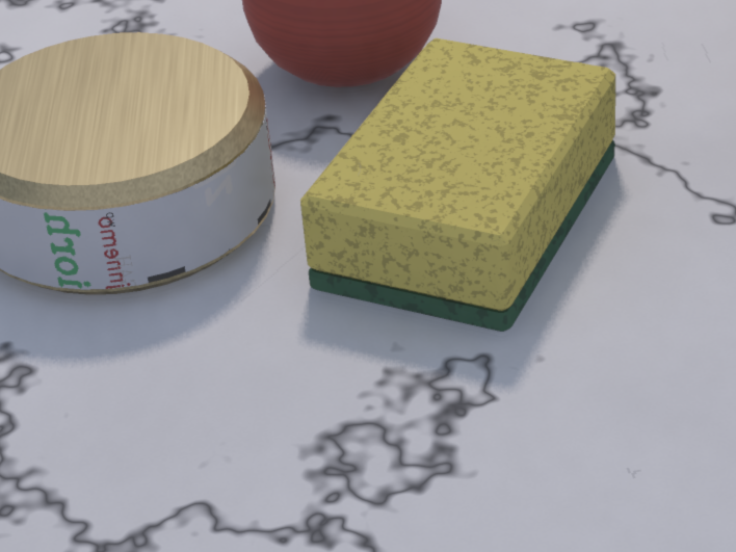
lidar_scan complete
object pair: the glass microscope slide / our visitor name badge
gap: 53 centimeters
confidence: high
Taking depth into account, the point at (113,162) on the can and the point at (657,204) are 14.8 centimeters apart.
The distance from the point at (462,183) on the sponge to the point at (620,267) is 5 centimeters.
